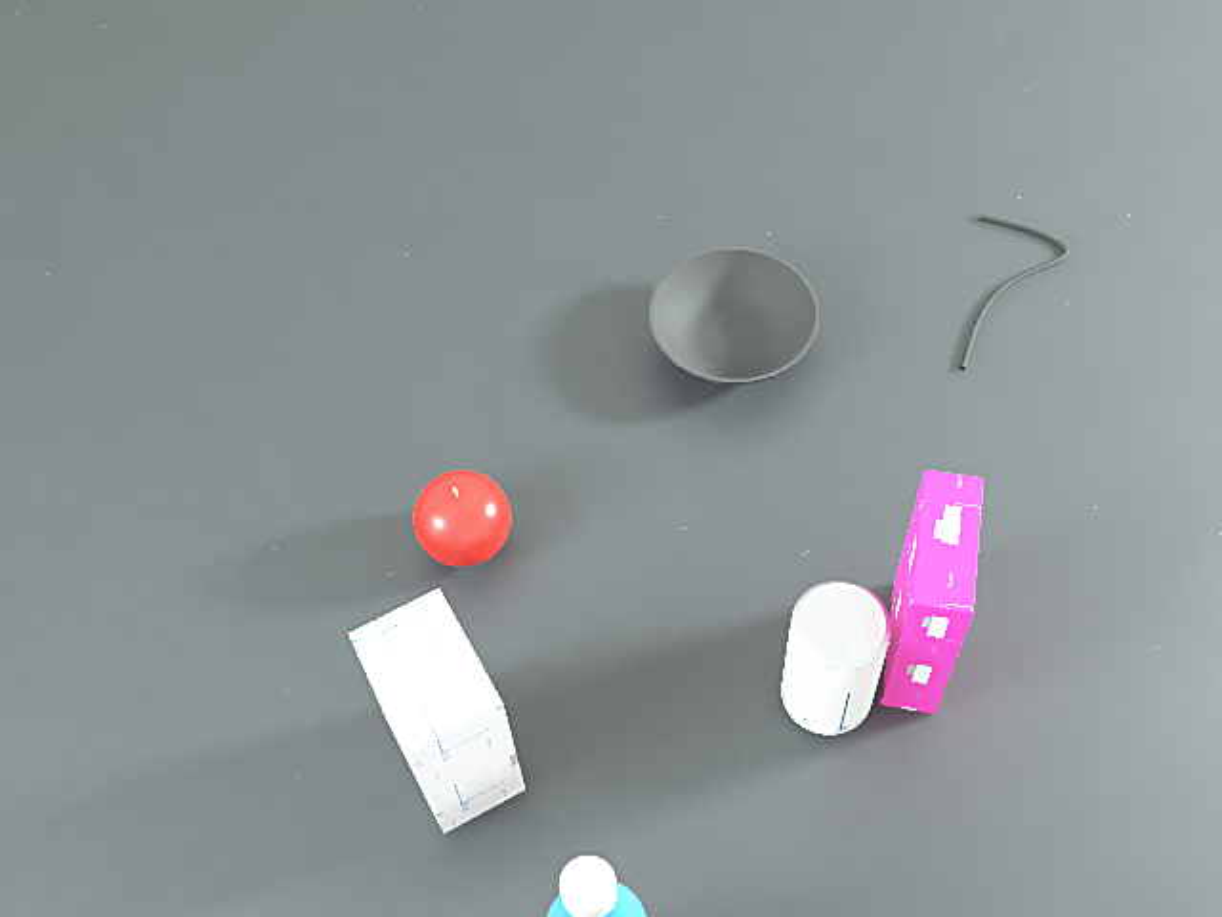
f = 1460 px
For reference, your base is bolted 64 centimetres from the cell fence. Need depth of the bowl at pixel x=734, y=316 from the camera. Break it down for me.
True span ≈ 14.0 cm
Edges: (650, 316), (818, 316)
Span in the image = 818 - 650 = 168 px
Depth = focal length · true span / span in the image = 1460 · 14.0 / 168 = 121.7 cm
